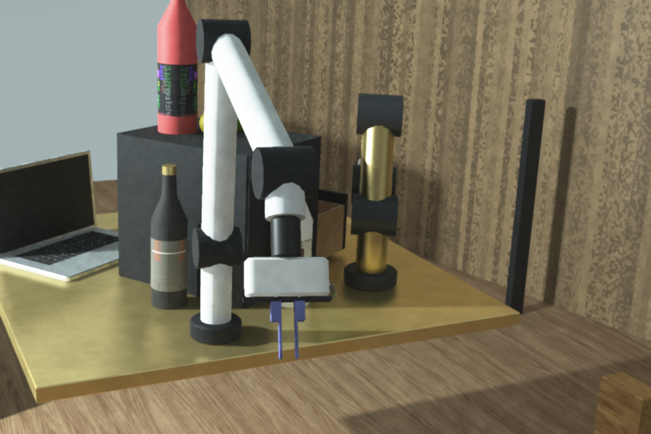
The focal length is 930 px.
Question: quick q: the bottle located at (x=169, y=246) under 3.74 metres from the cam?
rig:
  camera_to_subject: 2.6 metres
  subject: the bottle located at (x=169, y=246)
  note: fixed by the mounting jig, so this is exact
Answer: Yes.

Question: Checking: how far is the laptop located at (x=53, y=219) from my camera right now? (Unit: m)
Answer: Around 3.16 metres.

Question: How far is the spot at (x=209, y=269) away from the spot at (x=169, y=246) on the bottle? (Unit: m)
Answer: Around 0.25 metres.

